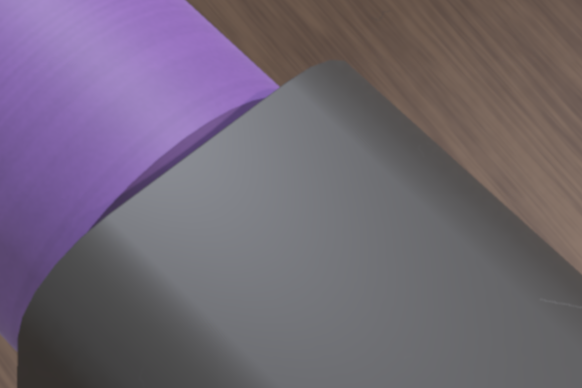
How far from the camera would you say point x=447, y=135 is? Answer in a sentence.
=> The z-distance from the camera to point x=447, y=135 is 0.48 metres.
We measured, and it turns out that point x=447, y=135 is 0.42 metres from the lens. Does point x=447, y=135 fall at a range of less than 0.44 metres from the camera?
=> Yes.
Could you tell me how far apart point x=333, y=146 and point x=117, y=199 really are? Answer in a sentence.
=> A straight line from point x=333, y=146 to point x=117, y=199 would be 0.03 metres long.
